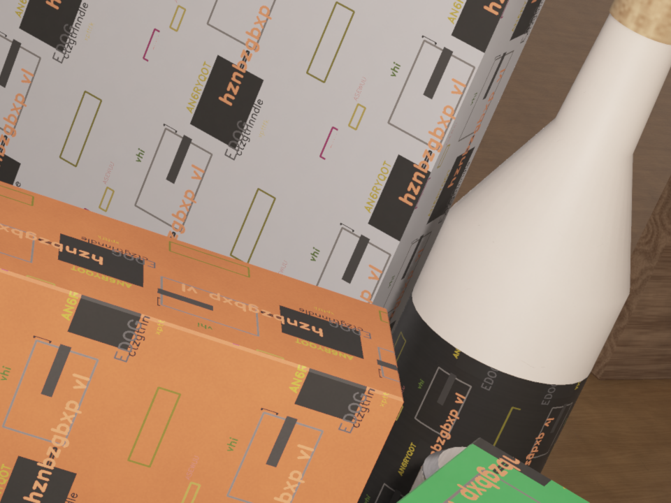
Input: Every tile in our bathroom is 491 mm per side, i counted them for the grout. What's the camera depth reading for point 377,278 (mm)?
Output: 963
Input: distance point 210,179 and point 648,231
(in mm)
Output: 2395
